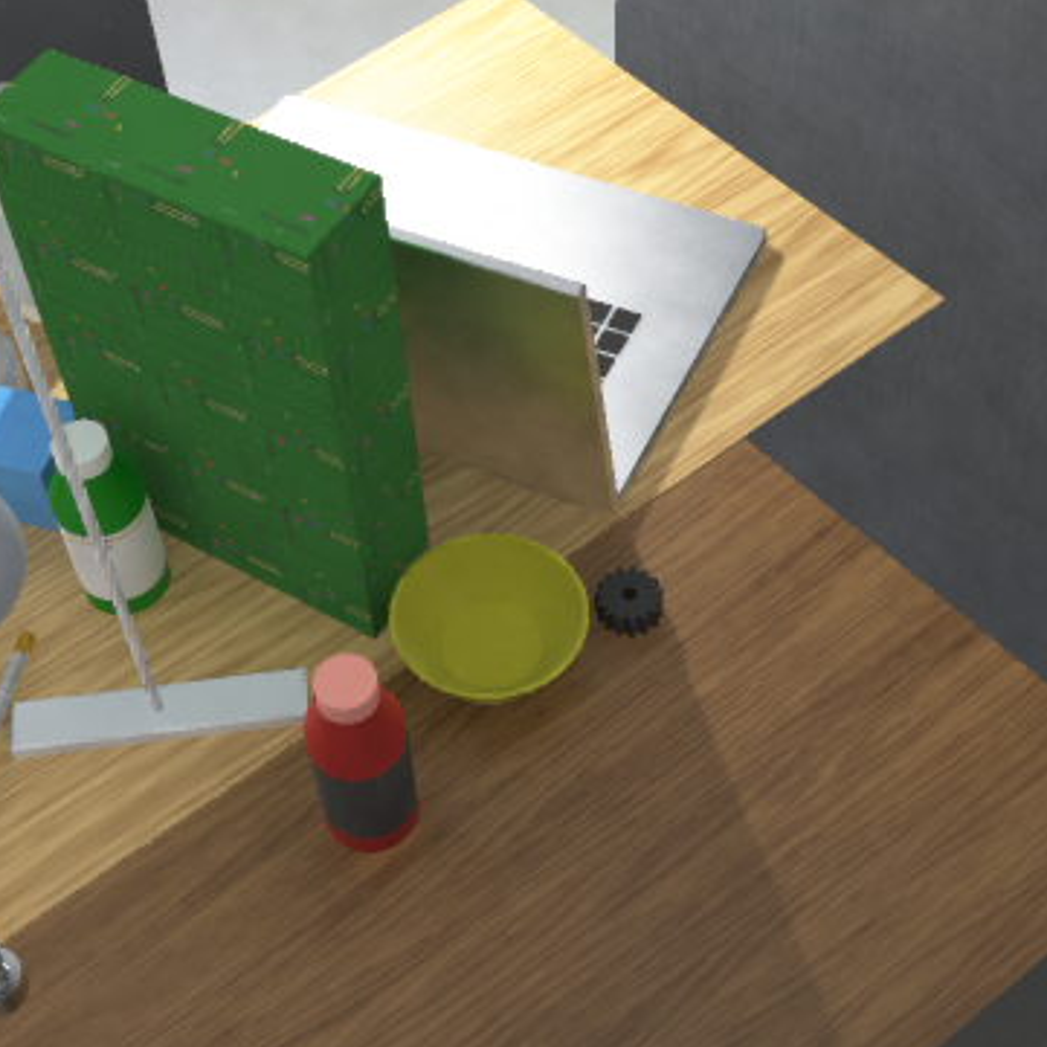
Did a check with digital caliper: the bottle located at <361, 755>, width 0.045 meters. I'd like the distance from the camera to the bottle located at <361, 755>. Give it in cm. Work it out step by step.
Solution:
True span ≈ 4.5 cm (as stated)
Endpoints: (312, 765), (407, 741)
Span in pixels = √((407 − 312)² + (765 − 741)²) = 98 px
Focal length ≈ 1870 px
Depth = focal length × true span ÷ span in pixels = 1870 × 4.5 ÷ 98 = 85.9 cm
